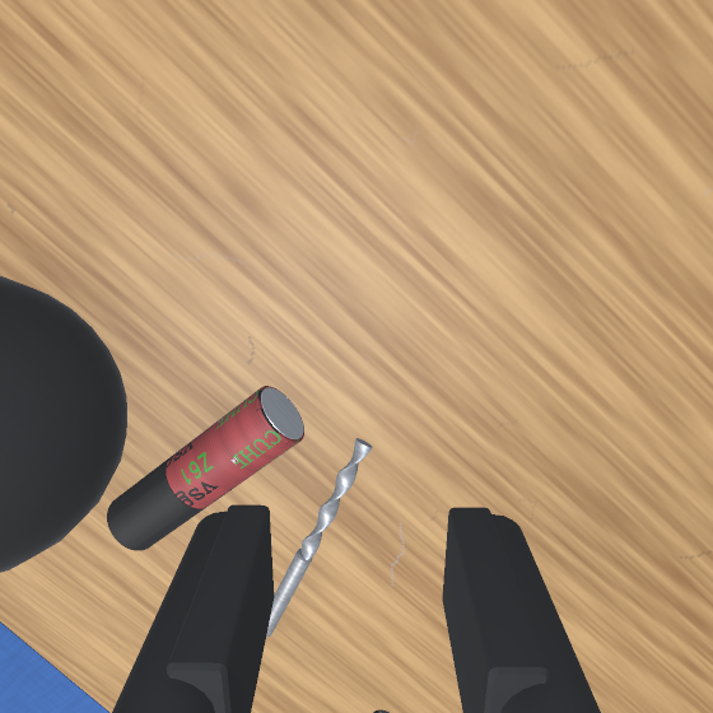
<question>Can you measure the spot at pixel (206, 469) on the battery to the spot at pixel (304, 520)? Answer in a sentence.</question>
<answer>The distance is about 3.1cm.</answer>
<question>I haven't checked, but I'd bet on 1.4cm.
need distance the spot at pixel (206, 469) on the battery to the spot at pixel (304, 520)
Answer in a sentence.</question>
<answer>I'd say 3.1cm.</answer>
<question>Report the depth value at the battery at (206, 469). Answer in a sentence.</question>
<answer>That's 11.6cm.</answer>
